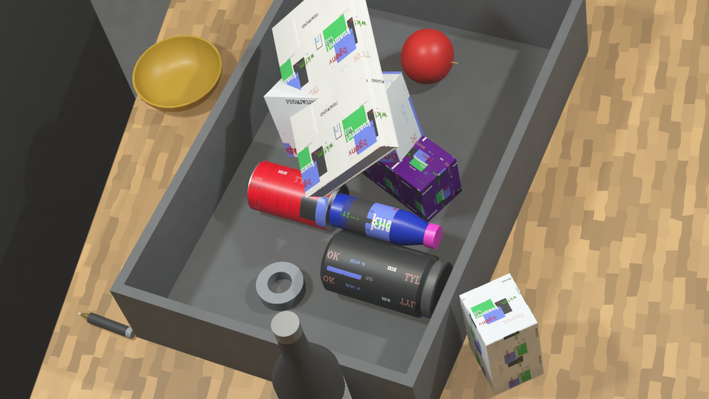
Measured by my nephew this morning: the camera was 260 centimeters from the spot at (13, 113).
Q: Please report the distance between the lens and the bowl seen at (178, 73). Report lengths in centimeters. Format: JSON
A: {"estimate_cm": 247}
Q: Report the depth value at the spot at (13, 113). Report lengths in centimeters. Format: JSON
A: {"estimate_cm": 260}
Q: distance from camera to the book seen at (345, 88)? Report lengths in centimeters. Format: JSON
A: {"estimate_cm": 210}
